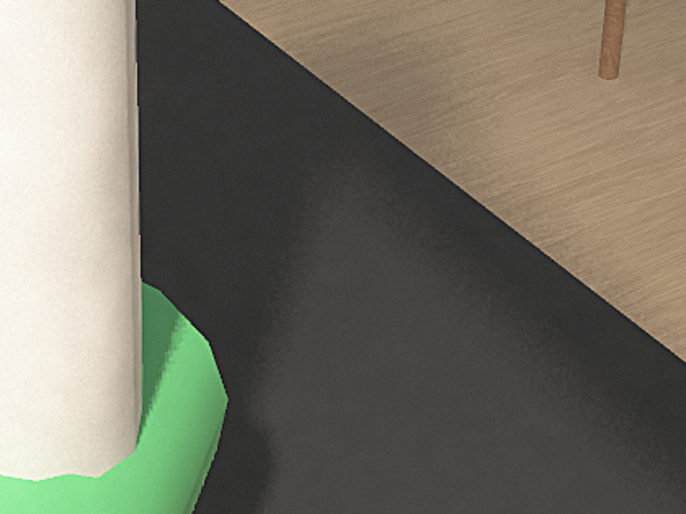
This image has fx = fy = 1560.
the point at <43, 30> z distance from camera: 0.337 m
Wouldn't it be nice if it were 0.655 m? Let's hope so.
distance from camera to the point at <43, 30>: 0.337 m
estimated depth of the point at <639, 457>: 0.653 m
